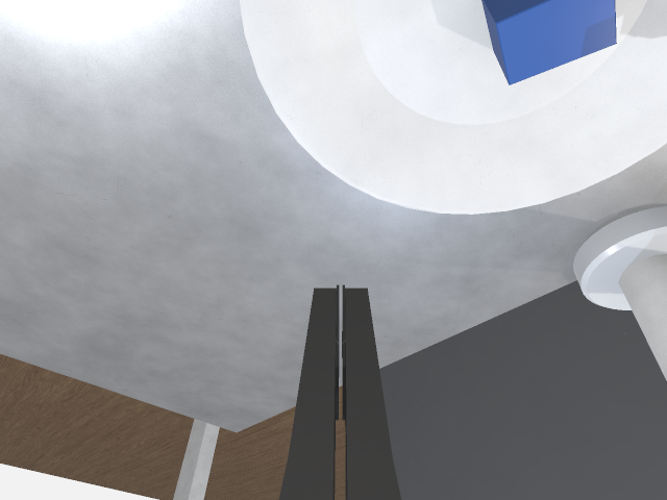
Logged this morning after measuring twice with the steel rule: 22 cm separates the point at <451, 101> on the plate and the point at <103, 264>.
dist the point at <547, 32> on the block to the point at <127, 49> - 15 cm.
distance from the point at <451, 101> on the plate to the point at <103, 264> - 22 cm.
